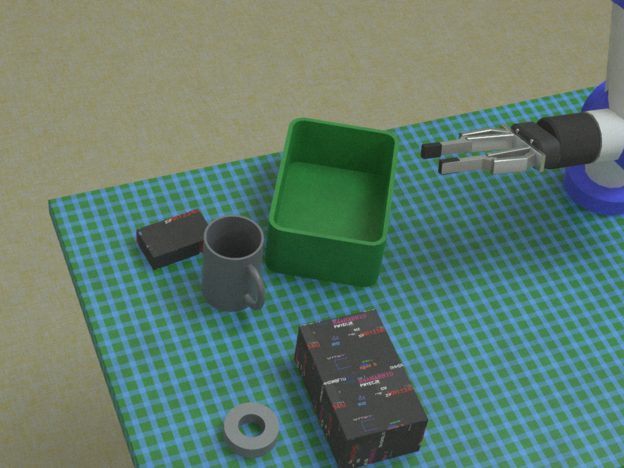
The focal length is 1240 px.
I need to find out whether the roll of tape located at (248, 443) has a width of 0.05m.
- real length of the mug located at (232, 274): 0.12m
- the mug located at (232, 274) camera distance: 1.53m
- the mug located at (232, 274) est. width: 0.07m
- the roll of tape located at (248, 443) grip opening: 0.06m
